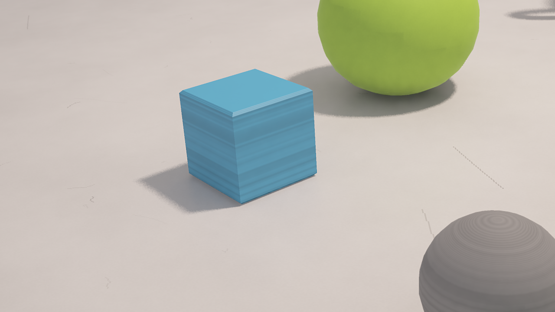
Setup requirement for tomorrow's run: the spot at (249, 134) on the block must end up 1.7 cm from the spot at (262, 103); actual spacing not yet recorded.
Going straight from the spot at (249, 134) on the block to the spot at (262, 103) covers 1.3 cm.
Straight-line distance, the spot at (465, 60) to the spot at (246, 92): 13.8 cm.
